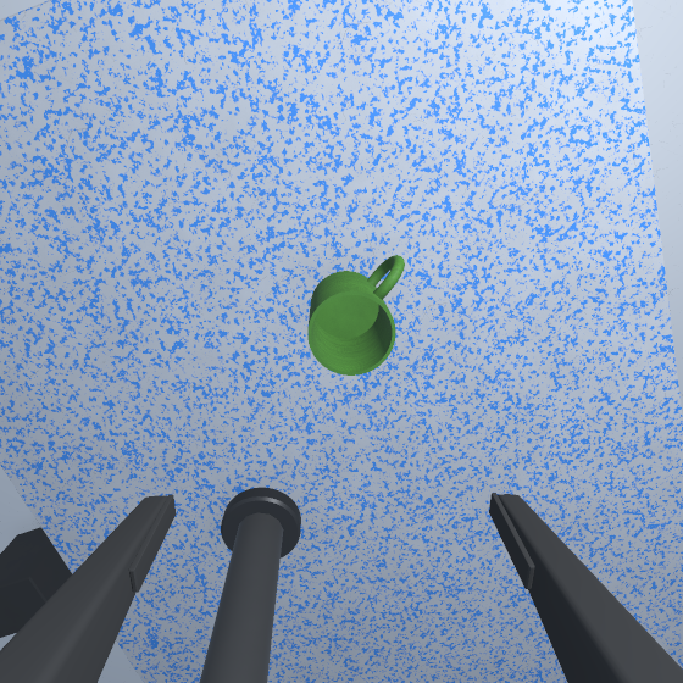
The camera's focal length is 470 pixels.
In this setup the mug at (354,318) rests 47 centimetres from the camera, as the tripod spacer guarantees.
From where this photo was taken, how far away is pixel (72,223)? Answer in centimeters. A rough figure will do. 44 centimetres
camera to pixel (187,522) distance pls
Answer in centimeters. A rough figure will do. 54 centimetres
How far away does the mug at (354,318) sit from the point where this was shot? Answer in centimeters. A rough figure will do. 47 centimetres
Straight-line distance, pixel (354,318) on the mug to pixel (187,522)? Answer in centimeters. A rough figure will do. 31 centimetres
